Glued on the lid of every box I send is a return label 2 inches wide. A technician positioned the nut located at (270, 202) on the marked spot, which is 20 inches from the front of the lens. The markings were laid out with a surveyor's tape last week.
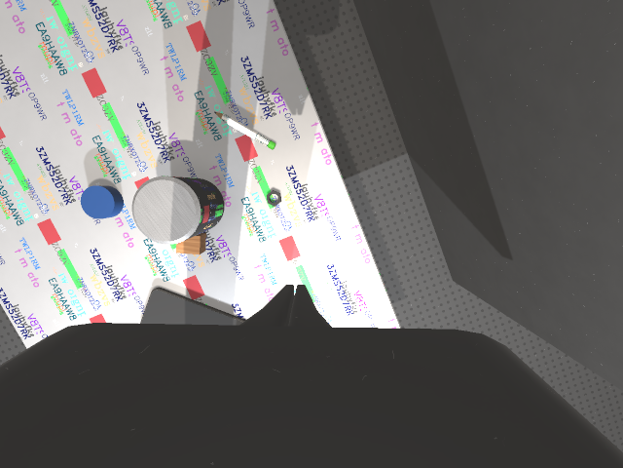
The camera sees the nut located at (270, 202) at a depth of 20 inches.
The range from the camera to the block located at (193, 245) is 20 inches.
